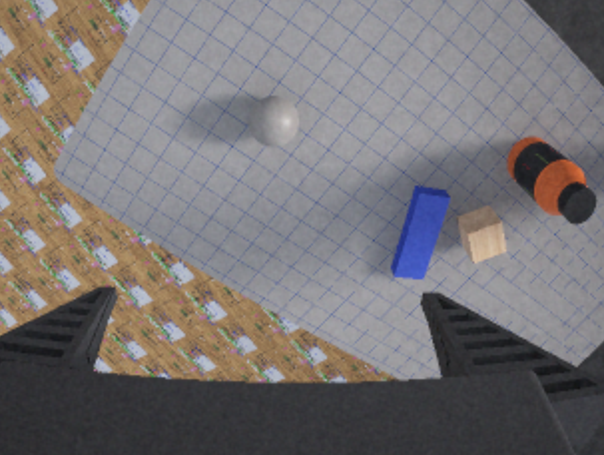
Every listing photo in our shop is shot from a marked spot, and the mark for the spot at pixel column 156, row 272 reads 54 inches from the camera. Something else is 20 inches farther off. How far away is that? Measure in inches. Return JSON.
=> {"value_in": 74}
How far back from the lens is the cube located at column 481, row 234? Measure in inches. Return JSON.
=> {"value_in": 17}
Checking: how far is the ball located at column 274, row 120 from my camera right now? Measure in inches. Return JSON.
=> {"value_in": 15}
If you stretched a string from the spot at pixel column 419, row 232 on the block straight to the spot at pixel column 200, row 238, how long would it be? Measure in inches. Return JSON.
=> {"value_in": 8}
